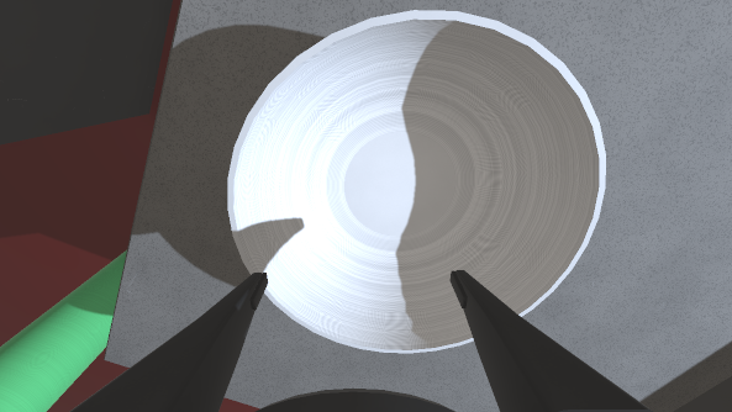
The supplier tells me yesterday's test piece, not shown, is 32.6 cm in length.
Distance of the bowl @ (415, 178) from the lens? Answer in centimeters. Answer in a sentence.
The camera is separated from the bowl @ (415, 178) by 20.4 cm.
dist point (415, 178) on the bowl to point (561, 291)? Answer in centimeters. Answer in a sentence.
The Euclidean distance from point (415, 178) on the bowl to point (561, 291) measures 16.5 cm.
